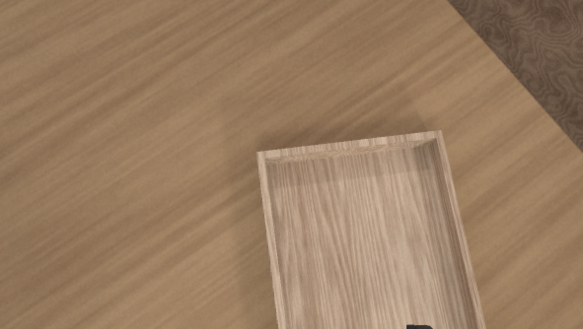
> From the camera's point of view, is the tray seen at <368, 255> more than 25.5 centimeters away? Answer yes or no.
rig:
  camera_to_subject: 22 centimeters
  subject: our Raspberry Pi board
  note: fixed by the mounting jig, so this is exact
Yes.
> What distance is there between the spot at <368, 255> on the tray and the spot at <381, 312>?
3.3 centimeters.
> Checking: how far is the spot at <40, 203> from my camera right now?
34.8 centimeters.
